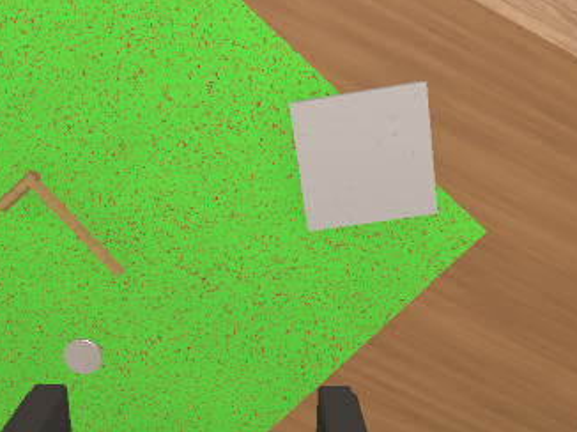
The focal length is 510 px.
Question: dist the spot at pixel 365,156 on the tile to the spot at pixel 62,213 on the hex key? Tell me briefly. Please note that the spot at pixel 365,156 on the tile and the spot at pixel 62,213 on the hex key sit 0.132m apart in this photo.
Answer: Straight line: 0.132m.

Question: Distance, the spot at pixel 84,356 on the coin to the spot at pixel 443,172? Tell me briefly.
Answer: Straight line: 0.186m.

